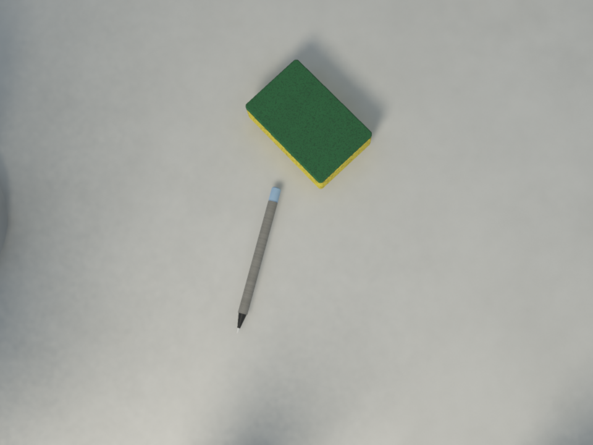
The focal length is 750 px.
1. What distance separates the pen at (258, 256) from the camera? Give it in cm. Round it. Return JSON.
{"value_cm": 63}
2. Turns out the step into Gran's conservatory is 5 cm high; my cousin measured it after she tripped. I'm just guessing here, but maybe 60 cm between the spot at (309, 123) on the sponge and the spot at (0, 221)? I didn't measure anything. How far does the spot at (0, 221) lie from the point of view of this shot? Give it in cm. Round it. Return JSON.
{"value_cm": 64}
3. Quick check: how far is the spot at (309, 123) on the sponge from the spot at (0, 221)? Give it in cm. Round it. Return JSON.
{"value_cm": 28}
